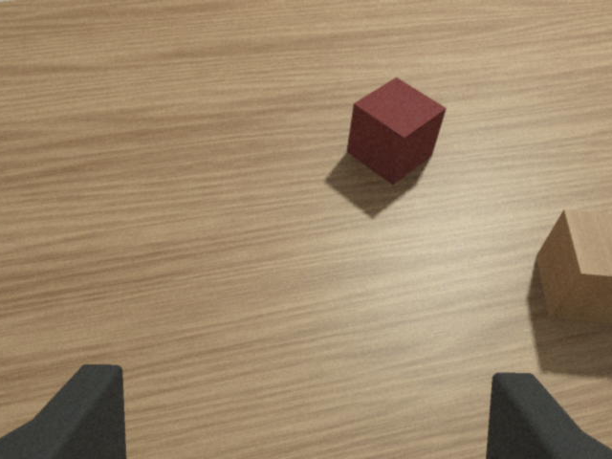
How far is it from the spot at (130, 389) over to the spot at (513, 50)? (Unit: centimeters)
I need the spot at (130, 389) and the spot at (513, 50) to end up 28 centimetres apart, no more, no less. 42 centimetres
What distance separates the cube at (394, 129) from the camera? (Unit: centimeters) 38 centimetres
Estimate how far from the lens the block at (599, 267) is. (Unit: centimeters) 32 centimetres
